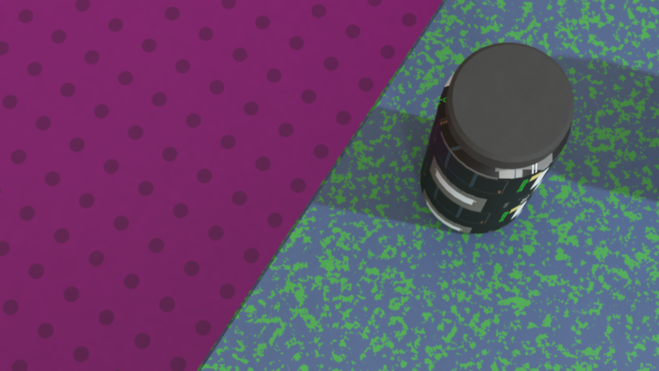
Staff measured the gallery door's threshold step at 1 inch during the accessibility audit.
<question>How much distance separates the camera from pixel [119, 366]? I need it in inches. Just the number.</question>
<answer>48.4</answer>
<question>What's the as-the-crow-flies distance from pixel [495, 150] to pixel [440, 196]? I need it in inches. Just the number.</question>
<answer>3.8</answer>
